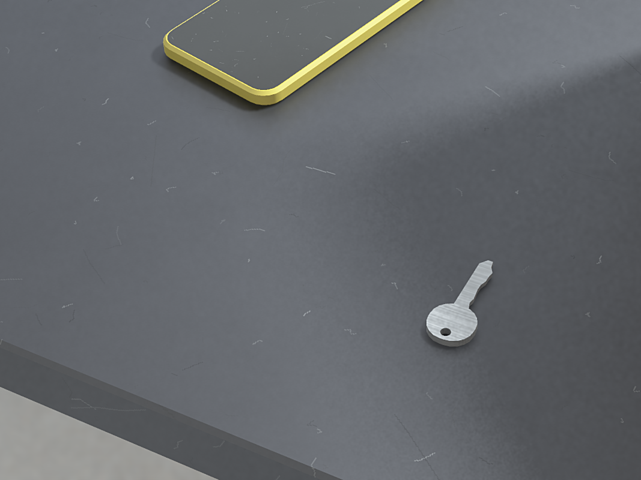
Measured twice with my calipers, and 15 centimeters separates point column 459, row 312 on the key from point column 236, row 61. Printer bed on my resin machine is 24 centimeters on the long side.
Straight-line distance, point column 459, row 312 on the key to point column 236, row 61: 15 centimeters.
